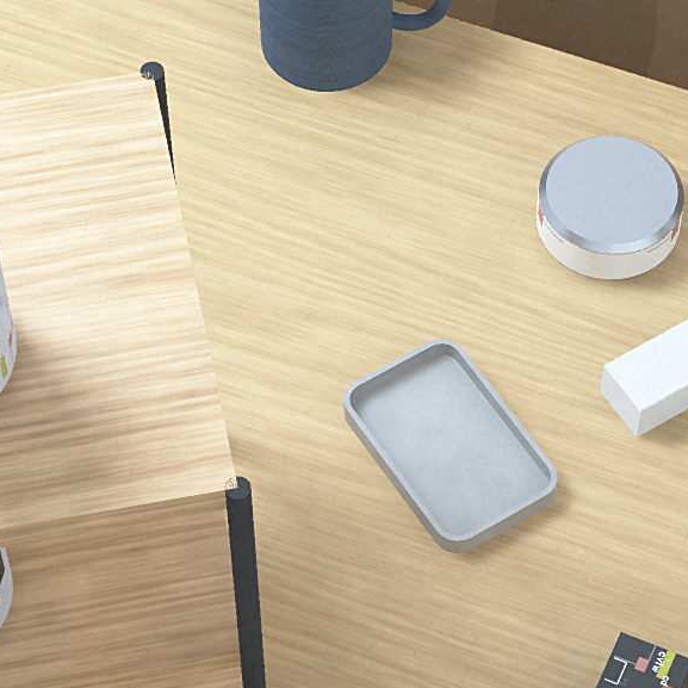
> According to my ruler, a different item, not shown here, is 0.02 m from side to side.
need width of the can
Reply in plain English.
0.08 m wide.
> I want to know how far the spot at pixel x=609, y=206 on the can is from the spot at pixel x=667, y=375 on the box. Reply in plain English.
Close to 0.11 m.
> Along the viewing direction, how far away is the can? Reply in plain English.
It's about 1.61 m away.
